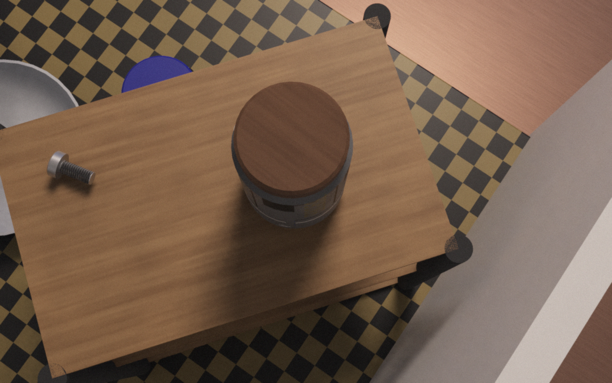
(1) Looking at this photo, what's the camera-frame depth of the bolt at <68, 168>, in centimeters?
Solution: roughly 58.2 cm
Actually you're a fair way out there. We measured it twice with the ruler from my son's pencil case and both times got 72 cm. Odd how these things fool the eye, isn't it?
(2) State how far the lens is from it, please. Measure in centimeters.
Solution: 72 cm
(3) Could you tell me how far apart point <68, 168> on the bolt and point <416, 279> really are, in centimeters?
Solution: roughly 41.9 cm
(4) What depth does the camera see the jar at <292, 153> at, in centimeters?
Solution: roughly 57.7 cm
